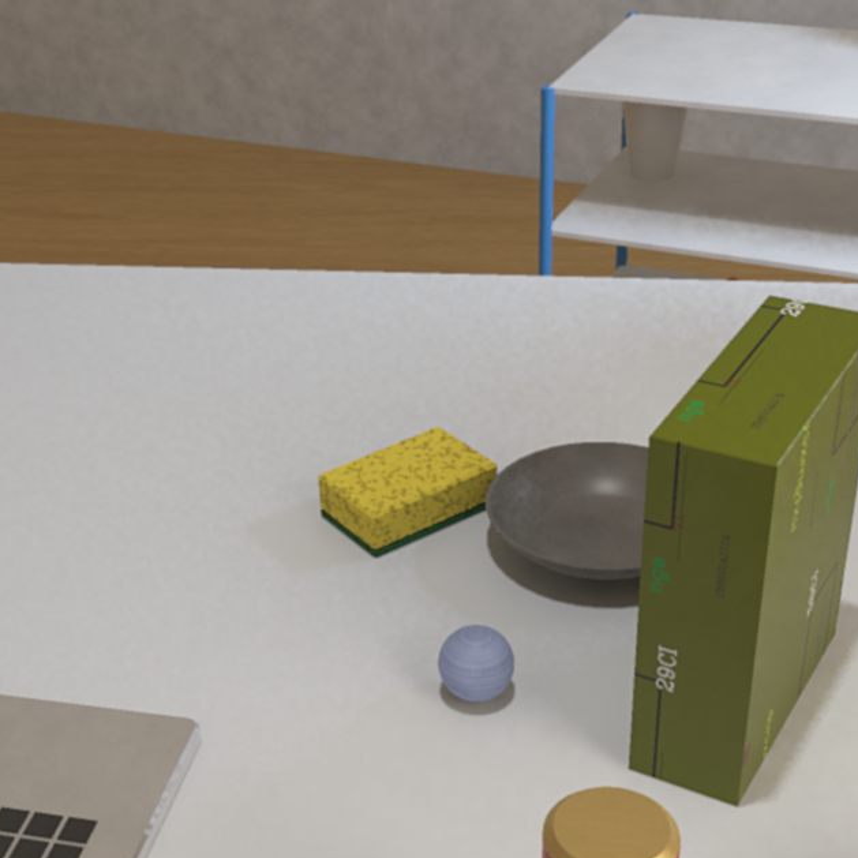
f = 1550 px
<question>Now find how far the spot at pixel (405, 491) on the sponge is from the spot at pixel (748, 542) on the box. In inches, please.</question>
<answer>Approx. 12.8 in.</answer>
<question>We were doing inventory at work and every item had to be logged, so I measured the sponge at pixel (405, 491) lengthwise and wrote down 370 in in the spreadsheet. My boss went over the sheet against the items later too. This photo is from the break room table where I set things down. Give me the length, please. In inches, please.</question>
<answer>About 4.4 in, going by the photo. Is 370 in a typo?</answer>
